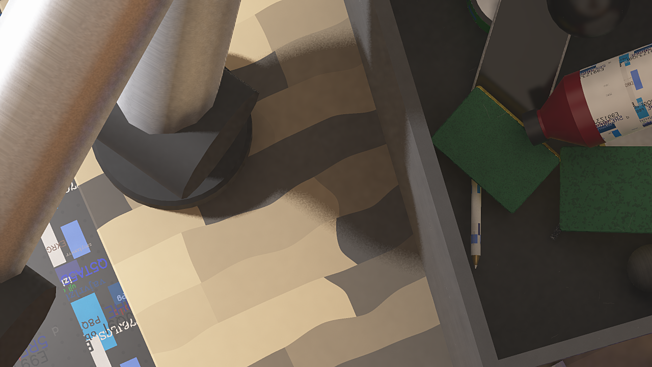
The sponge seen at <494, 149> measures 0.07 m across.
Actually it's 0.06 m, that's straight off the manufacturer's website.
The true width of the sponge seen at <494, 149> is 0.06 m.
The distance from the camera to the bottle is 1.36 m.
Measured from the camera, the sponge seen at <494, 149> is 1.42 m away.
